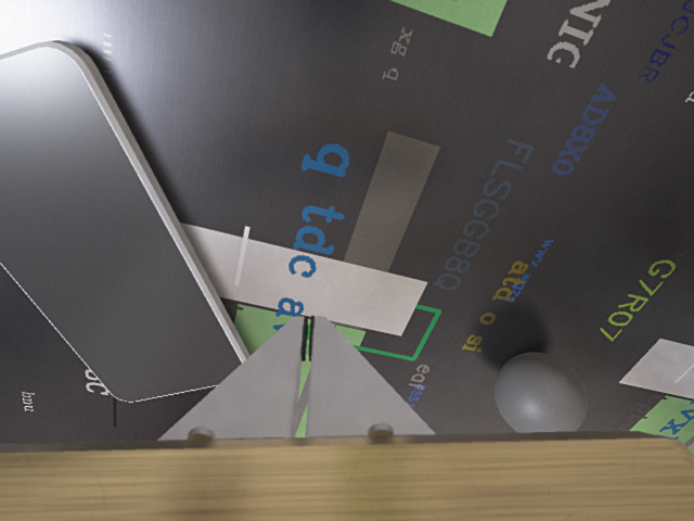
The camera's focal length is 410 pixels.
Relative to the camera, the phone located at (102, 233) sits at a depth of 158 mm.
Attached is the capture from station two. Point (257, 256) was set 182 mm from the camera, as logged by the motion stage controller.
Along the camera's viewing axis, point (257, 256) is 182 mm out.
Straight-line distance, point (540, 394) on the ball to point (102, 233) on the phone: 200 mm.
